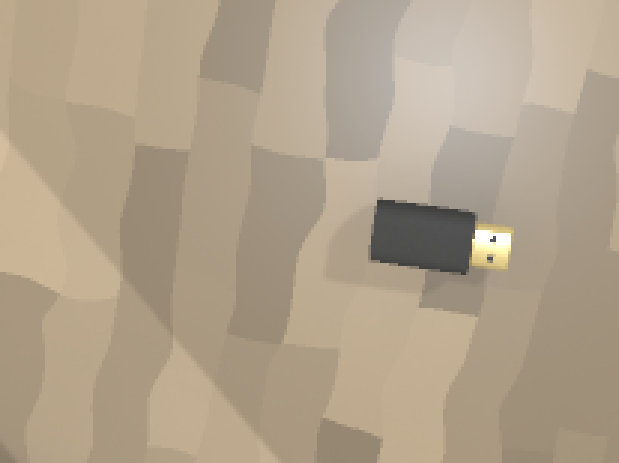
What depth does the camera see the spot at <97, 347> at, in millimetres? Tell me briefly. 242 mm or so.
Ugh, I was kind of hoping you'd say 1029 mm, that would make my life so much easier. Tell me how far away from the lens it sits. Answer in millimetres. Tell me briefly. Maybe 242 mm.
